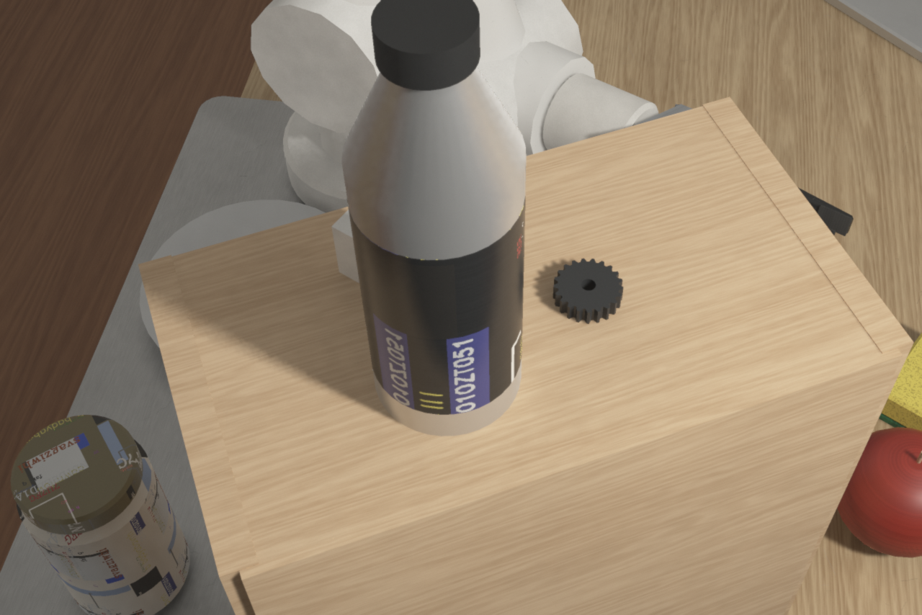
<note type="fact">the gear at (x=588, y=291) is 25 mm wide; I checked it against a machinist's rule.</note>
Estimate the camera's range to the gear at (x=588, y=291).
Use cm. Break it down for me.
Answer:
Real size ≈ 2.5 cm (from the question)
Opposite edges: (553, 291), (622, 291)
Apparent size = 622 − 553 = 69 px
Focal length ≈ 1190 px
Distance from the camera = focal length × real size / apparent size = 1190 × 2.5 / 69 = 43.1 cm
